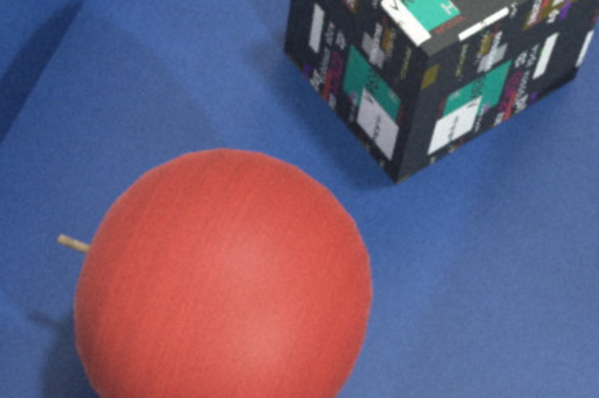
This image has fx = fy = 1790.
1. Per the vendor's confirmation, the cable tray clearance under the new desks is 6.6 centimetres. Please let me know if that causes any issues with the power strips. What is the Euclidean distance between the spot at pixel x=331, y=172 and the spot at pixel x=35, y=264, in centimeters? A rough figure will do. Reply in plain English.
I get 10 centimetres.
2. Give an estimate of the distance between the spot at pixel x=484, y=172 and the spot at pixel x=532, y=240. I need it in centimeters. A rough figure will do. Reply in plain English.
Roughly 3 centimetres in a straight line.
